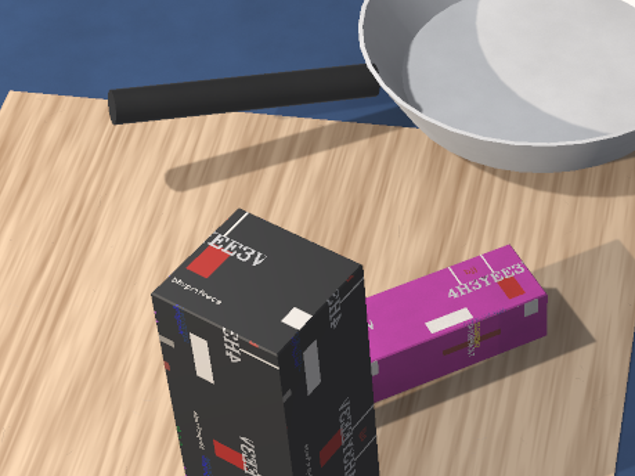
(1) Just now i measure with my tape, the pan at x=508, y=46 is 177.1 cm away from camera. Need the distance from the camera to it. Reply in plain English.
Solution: Based on your figure, 177.1 cm.
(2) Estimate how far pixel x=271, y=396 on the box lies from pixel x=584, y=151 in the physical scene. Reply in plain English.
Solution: I get 48.5 cm.
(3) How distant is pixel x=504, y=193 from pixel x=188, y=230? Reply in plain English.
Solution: Straight line: 26.3 cm.
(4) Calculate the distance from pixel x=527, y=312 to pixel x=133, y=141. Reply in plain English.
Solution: It comes to 41.2 cm.
